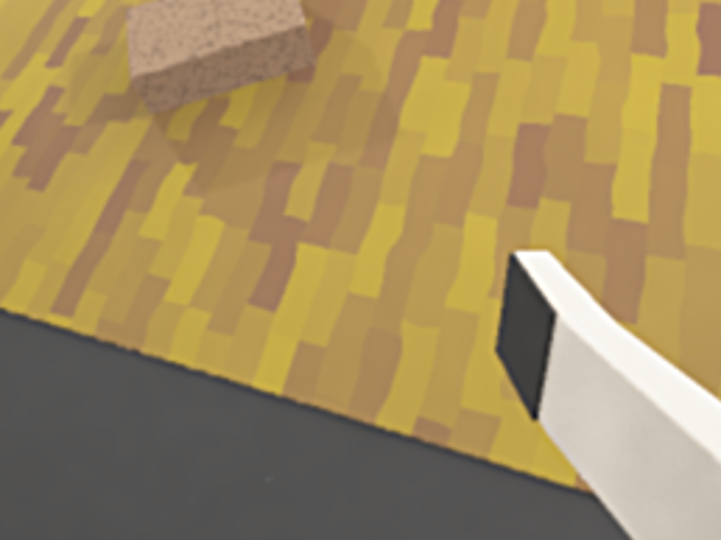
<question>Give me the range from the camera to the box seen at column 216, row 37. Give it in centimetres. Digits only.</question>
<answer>35.4</answer>
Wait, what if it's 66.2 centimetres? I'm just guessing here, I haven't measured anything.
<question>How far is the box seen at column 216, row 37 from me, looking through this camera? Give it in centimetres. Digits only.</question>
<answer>35.4</answer>
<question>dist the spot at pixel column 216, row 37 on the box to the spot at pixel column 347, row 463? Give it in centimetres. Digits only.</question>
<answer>20.9</answer>
